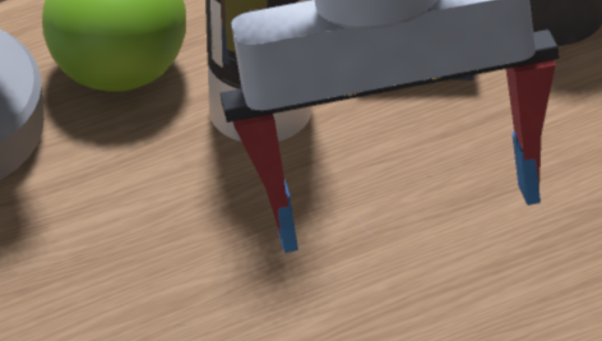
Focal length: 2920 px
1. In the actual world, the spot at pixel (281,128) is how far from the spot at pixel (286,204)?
approximately 51.3 centimetres
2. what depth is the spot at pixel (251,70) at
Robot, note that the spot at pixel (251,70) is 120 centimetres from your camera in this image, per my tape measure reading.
120 centimetres
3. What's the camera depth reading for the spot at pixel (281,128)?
approximately 177.9 centimetres
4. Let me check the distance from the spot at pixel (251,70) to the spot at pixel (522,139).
approximately 12.3 centimetres
